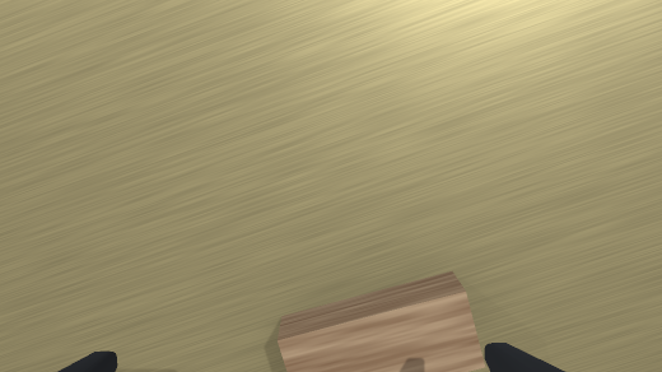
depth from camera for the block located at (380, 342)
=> 21.6 centimetres
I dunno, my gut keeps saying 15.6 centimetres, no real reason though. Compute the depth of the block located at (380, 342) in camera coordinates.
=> 21.6 centimetres
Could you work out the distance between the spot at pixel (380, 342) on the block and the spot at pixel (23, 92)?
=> 16 centimetres
